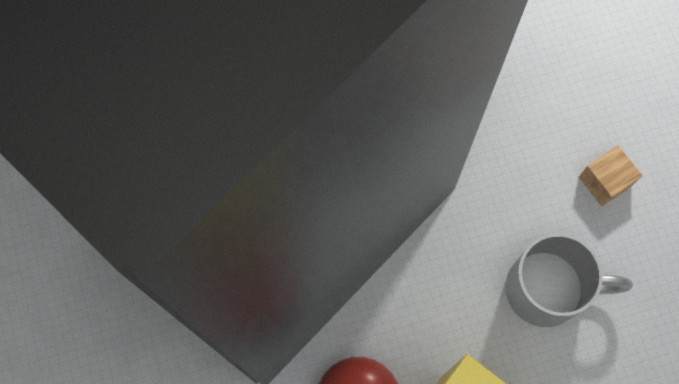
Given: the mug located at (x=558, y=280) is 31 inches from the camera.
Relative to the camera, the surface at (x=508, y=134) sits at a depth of 32.6 inches.
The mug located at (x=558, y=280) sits 31 inches from the camera.
